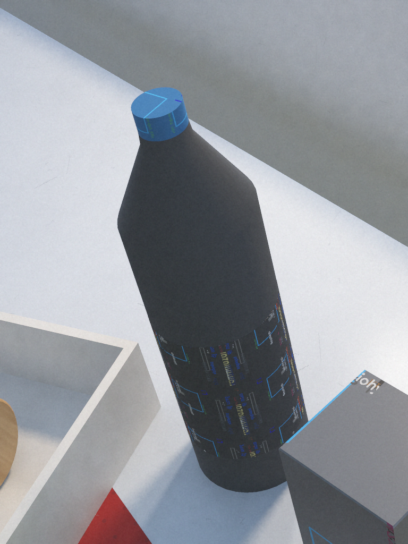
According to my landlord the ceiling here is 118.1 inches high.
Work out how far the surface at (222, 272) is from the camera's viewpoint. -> 25.6 inches.
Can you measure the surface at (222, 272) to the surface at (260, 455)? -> ~6.8 inches
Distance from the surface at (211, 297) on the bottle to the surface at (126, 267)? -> About 13.8 inches.
